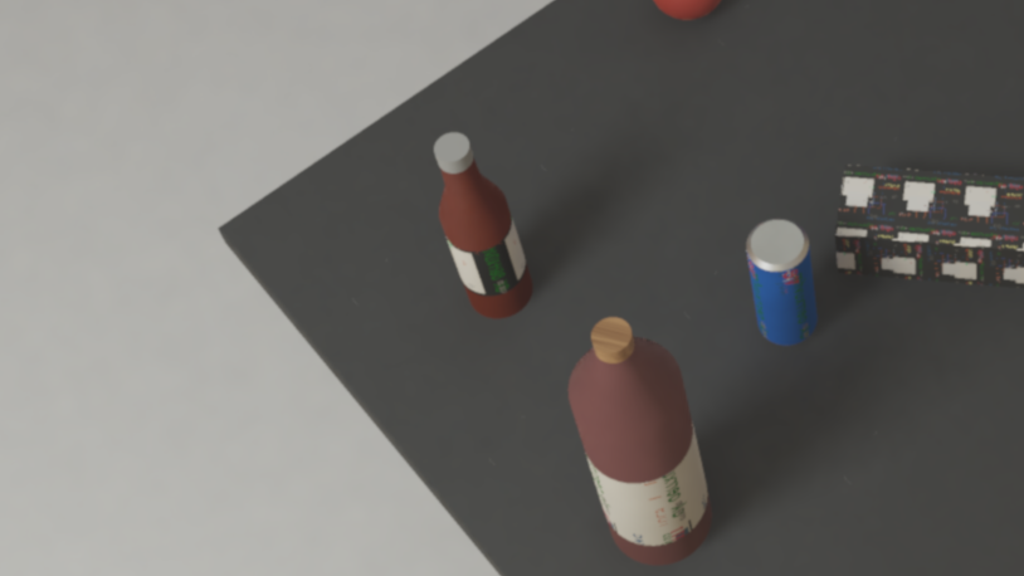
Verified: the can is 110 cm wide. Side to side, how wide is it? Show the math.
110 cm can't be right, so I'll go by the picture.
Depth ≈ 181.4 cm
Endpoints: (753, 286), (811, 278)
Apparent size = √((811 - 753)² + (286 - 278)²) = 59 px
Focal length ≈ 2130 px
Actual size = depth × apparent size / focal length = 181.4 × 59 / 2130 = 5.0 cm
